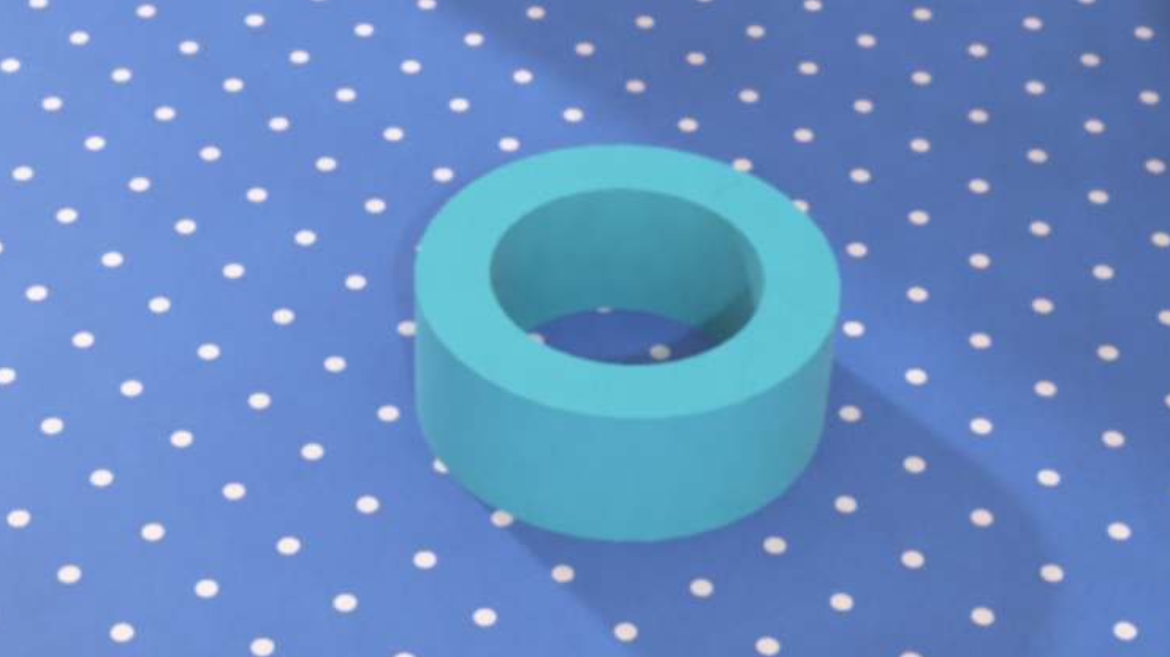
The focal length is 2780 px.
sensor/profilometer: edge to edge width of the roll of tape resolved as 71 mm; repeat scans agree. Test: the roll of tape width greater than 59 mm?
Yep
